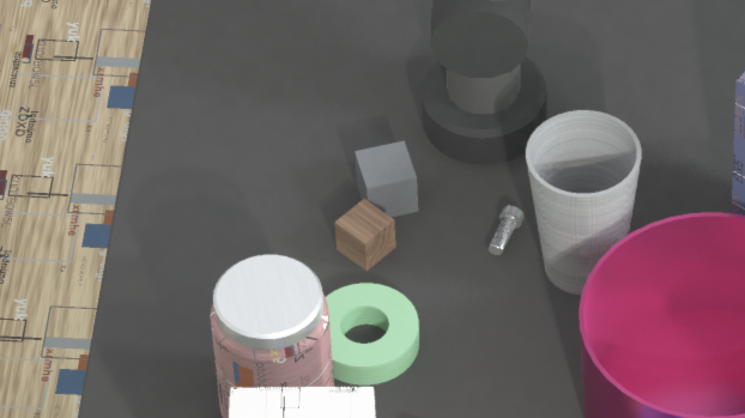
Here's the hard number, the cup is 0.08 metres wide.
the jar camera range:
3.39 metres
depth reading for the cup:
3.59 metres
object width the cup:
0.08 metres
